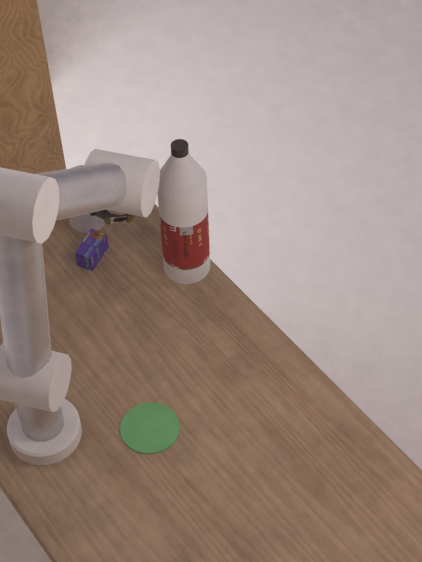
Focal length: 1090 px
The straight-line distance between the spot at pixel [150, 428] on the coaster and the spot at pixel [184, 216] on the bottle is 0.37 m.
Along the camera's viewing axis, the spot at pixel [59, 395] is 1.69 m out.
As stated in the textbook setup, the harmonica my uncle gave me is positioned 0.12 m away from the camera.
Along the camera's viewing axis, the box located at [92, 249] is 2.04 m out.
